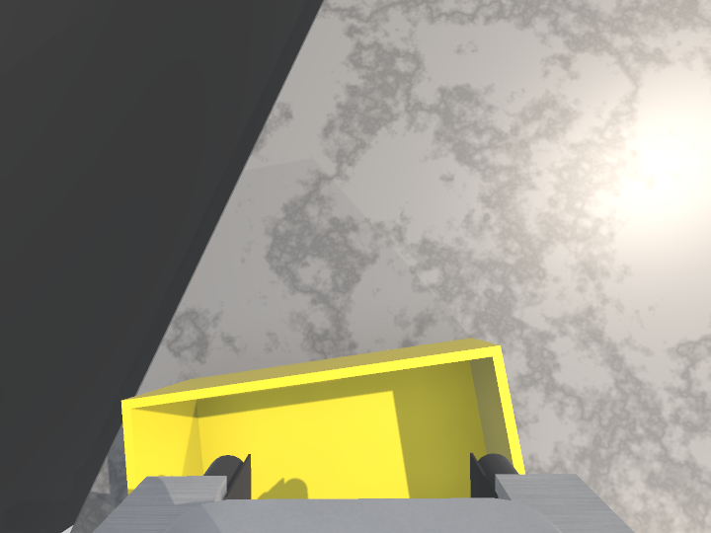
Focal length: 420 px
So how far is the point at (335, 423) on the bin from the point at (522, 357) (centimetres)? About 13.4 cm
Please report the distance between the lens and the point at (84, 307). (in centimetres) About 74.3 cm
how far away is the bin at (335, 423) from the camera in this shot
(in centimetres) About 28.2 cm
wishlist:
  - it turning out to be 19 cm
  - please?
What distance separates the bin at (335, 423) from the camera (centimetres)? About 28.2 cm
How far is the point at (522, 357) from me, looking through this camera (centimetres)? About 27.9 cm
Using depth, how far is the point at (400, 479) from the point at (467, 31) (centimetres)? About 32.1 cm
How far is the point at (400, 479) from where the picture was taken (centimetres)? About 27.4 cm
